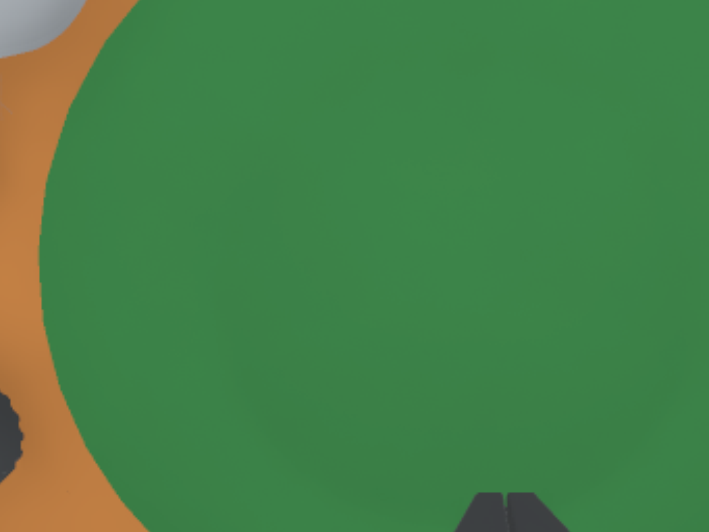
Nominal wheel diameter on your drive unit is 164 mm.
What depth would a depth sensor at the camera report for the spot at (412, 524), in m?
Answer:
approx. 0.219 m
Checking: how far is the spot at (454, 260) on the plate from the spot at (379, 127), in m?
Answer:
approx. 0.043 m
